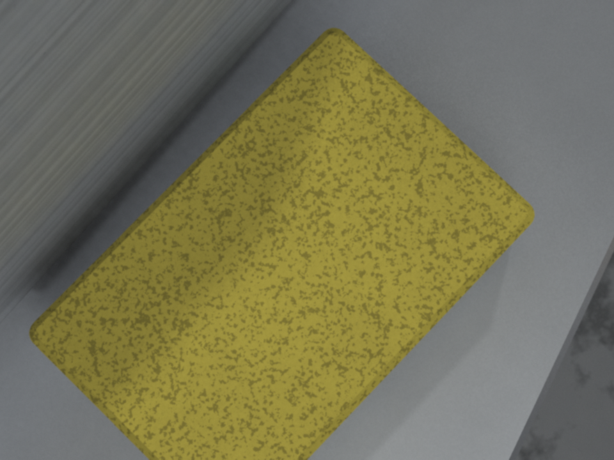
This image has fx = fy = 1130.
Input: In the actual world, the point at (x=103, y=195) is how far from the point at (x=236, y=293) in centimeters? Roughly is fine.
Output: about 5cm
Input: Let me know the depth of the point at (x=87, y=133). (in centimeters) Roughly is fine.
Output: about 26cm
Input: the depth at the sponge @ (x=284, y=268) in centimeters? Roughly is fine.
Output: about 27cm
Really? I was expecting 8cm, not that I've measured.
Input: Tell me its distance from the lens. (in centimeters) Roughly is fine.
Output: about 27cm
